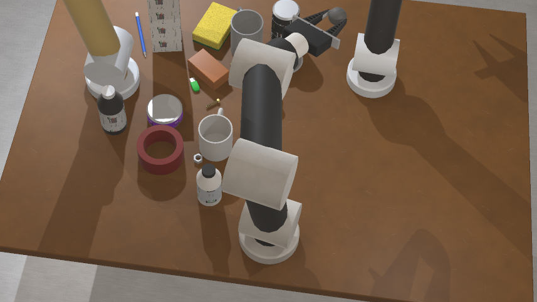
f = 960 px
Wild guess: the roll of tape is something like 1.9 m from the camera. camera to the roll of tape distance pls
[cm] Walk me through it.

True size ~ 10.3 cm
Edge pixels: (137, 151), (183, 148)
Size in pixels = sqrt((183 - 137)**2 + (151 - 148)**2) = 46 px
Depth = focal length * true size / size in pixels = 960 * 10.3 / 46 = 215.0 cm
